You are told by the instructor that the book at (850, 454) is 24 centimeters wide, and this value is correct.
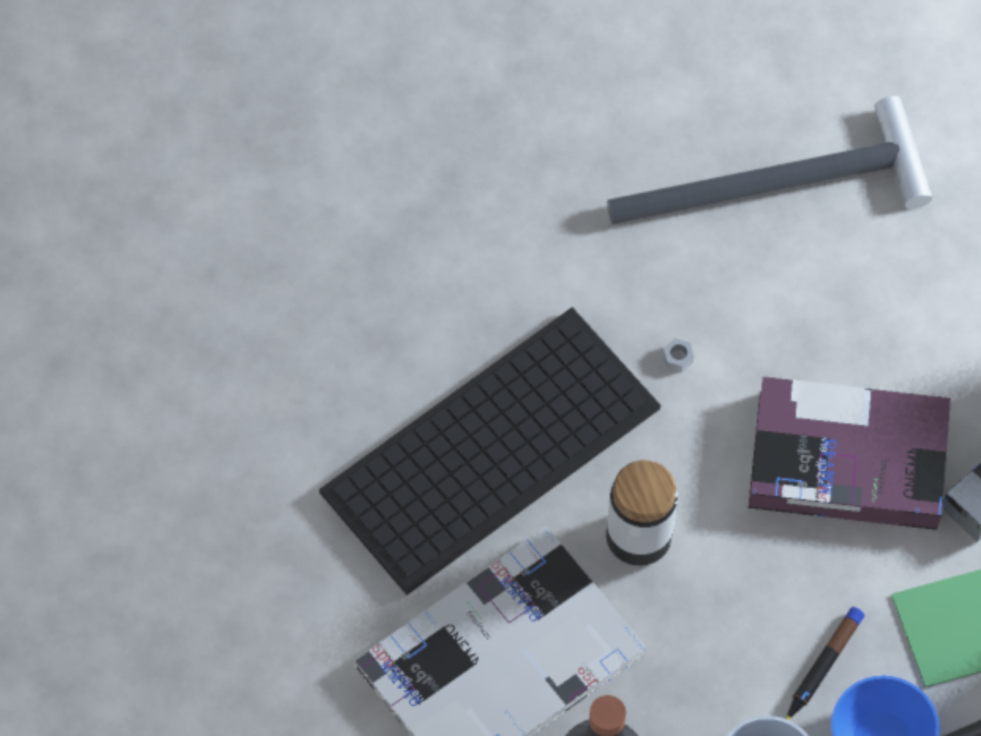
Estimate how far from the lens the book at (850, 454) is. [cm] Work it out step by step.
Real span: about 24.0 cm (as stated)
Endpoints: (755, 442), (945, 464)
Span in the image = sqrt((945 - 755)^2 + (464 - 442)^2) = 191 px
Focal length: about 4000 px
Depth = focal length * real span / span in the image = 4000 * 24.0 / 191 = 502.6 cm
